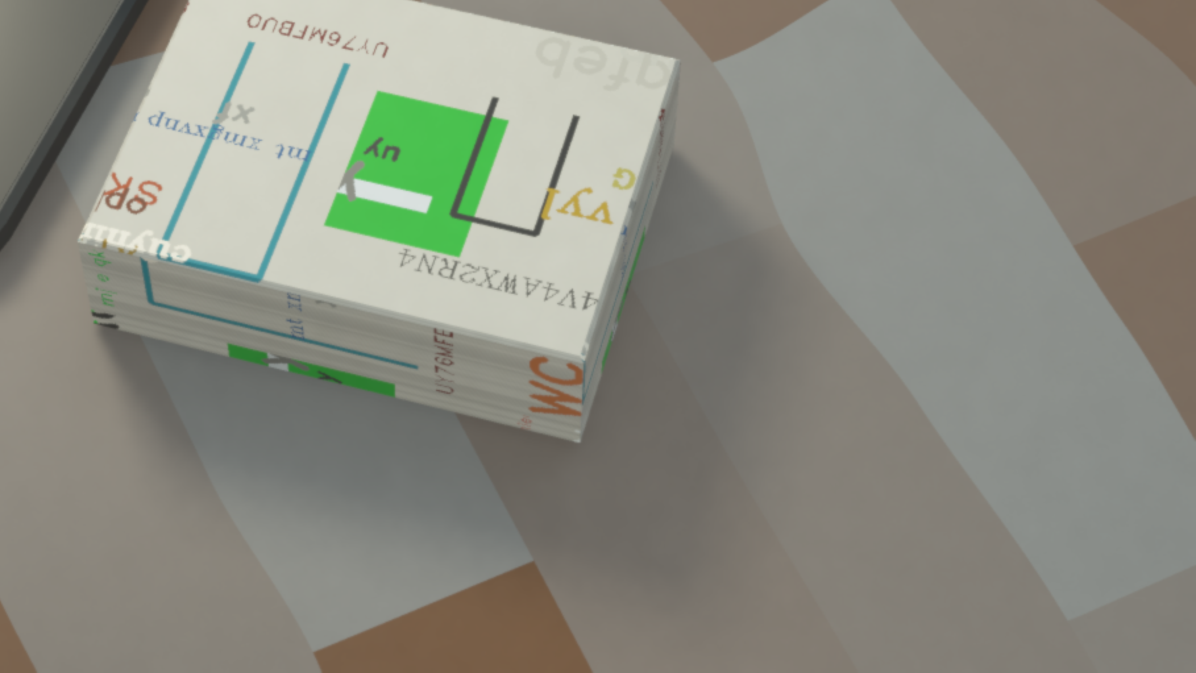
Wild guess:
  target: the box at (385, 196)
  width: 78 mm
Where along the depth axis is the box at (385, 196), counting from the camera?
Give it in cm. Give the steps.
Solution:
Actual size ≈ 9.0 cm
Edge pixels: (130, 128), (639, 253)
Size in the image = √((639 - 130)² + (253 - 128)²) = 524 px
Focal length ≈ 2890 px
Distance = focal length · actual size / size in the image = 2890 · 9.0 / 524 = 49.6 cm
